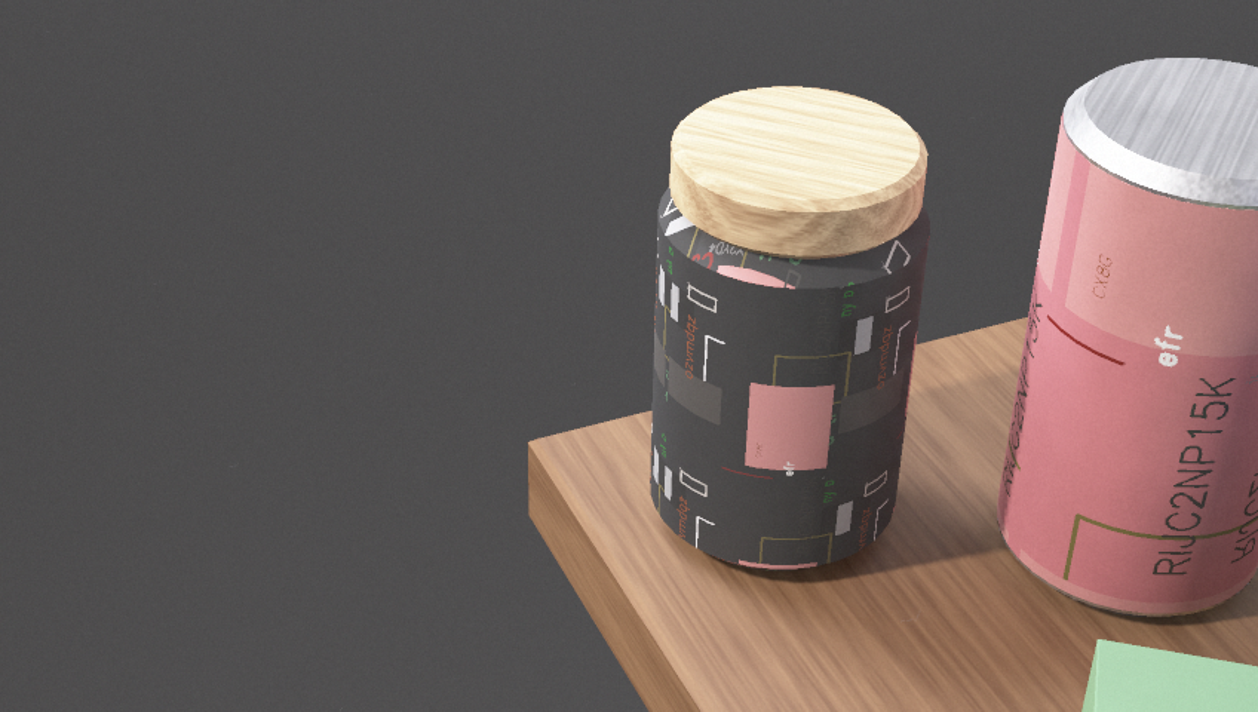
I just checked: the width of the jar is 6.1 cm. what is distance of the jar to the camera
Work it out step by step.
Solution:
True size = 6.1 cm (your figure)
Edges: (656, 312), (914, 344)
Size in the image = sqrt((914 - 656)^2 + (344 - 312)^2) = 260 px
Focal length ≈ 1850 px
Distance = focal length * true size / size in the image = 1850 * 6.1 / 260 = 43.4 cm
